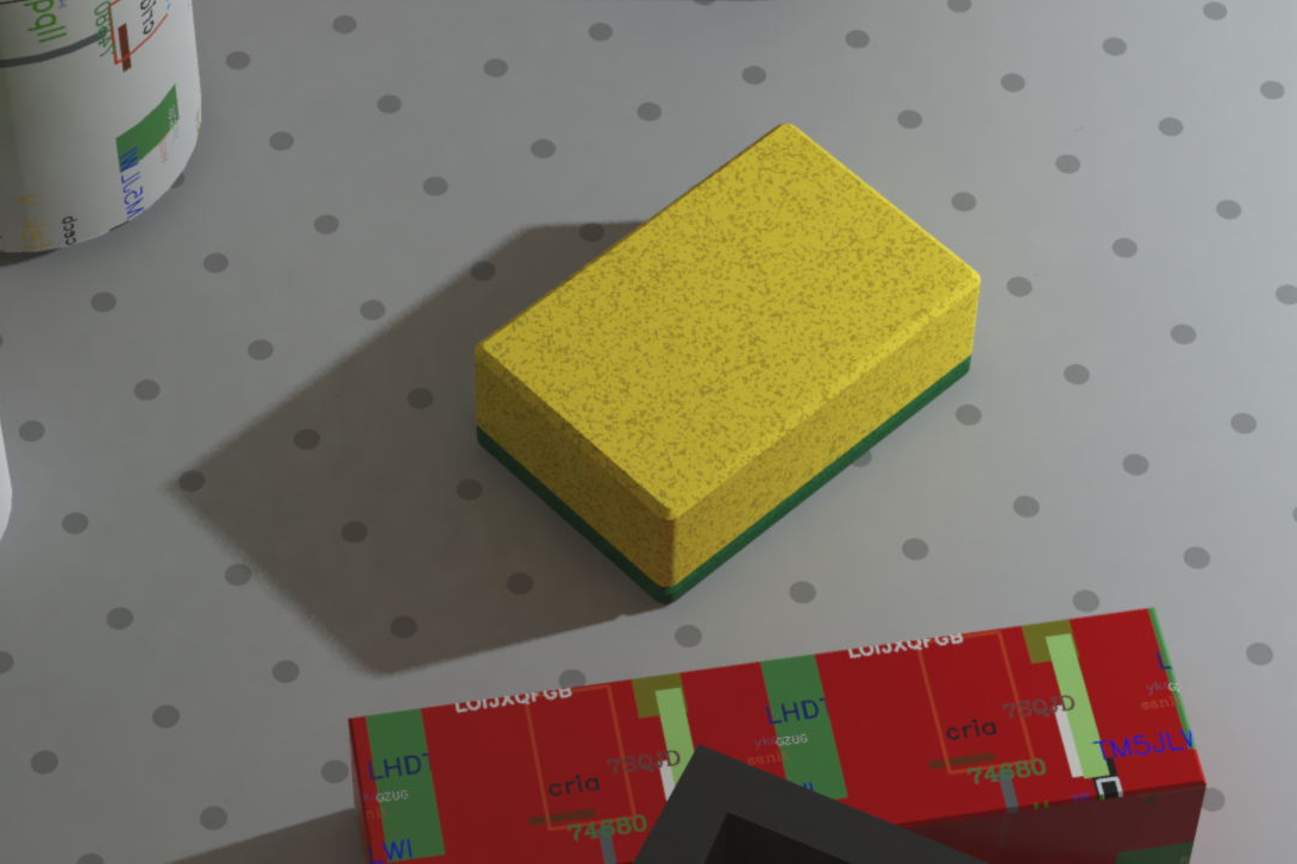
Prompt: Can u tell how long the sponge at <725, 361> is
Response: 10.7cm

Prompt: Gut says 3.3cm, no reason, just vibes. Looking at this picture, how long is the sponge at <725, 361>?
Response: 10.7cm

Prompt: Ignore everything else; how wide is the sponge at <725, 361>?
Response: 7.3cm

